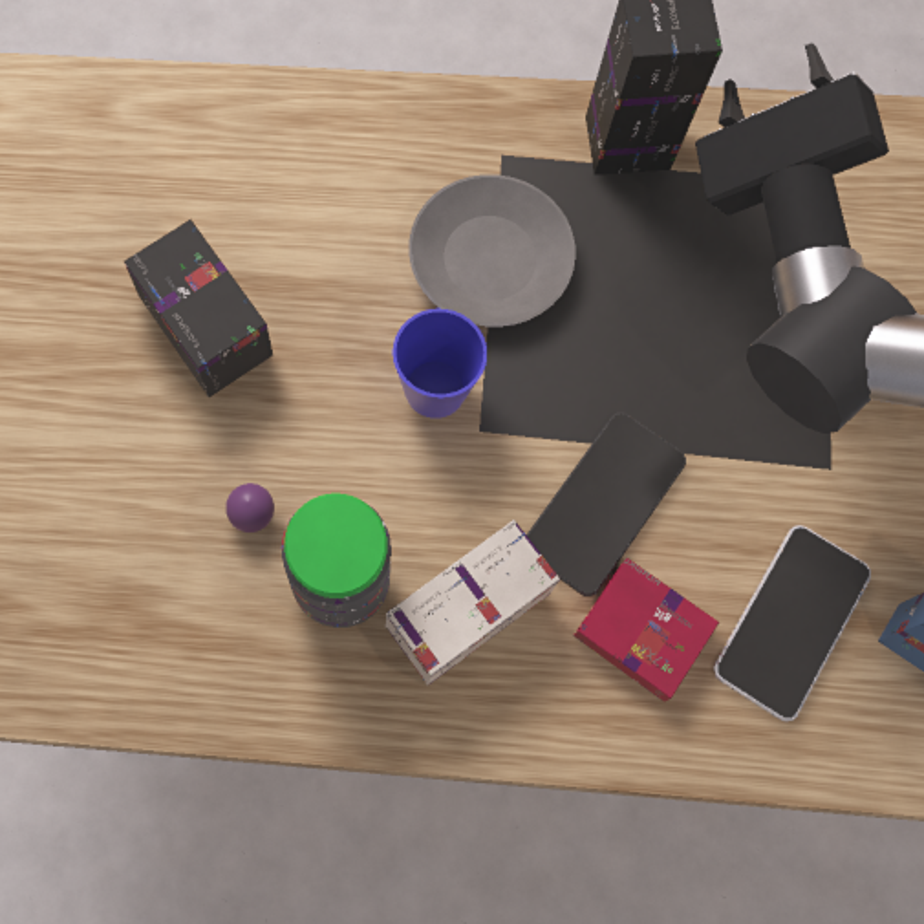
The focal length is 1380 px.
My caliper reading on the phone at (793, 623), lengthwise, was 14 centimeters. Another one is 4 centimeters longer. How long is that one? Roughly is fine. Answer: 18 centimeters
